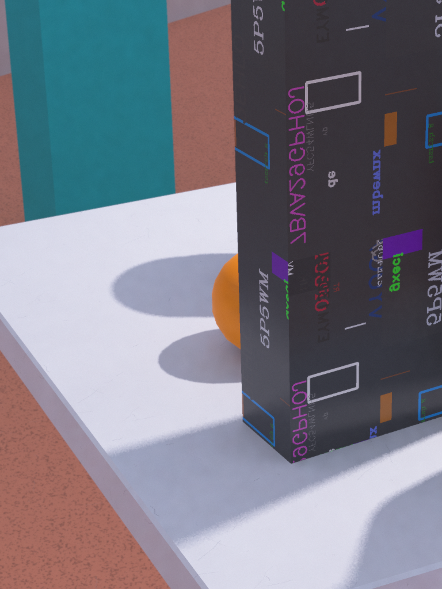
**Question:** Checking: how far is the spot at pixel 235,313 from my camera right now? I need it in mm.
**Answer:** 878 mm

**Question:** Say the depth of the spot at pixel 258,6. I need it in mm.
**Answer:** 714 mm

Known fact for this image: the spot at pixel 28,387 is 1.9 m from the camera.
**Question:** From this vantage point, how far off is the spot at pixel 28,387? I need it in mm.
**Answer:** 1900 mm

